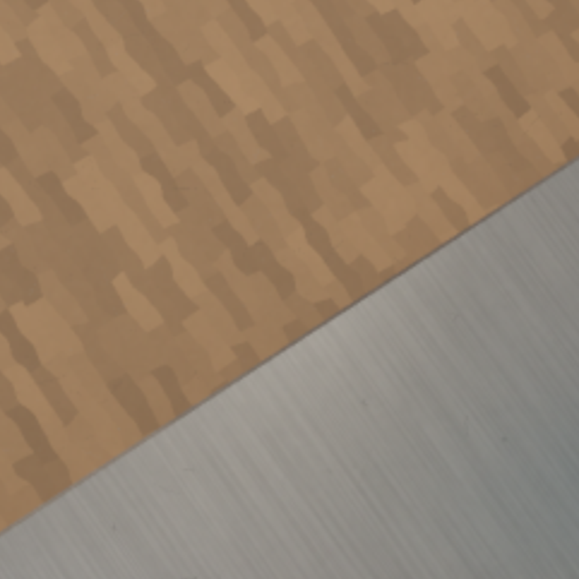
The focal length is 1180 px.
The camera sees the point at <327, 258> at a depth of 51 inches.
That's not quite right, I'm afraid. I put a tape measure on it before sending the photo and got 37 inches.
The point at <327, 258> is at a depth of 37 inches.
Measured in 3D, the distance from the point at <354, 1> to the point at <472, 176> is 7 inches.
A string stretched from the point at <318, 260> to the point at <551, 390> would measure 24 inches.
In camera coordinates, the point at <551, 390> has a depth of 13 inches.
